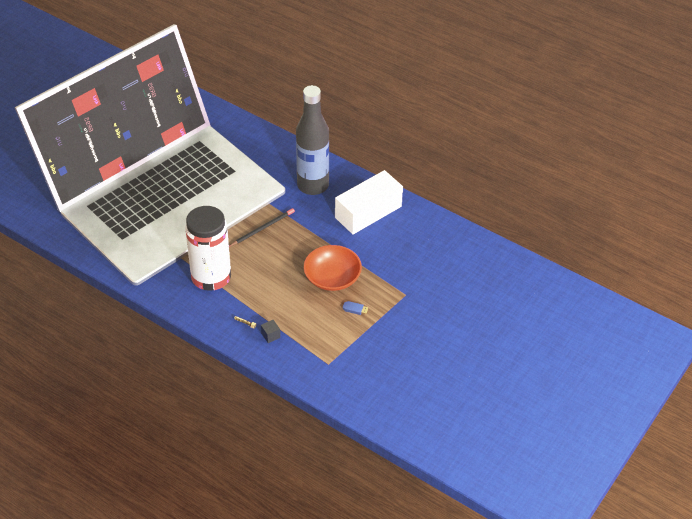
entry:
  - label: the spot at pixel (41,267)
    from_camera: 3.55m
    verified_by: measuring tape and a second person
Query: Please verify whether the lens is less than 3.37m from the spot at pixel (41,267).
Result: no
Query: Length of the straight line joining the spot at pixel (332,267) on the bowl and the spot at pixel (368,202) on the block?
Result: 0.16m
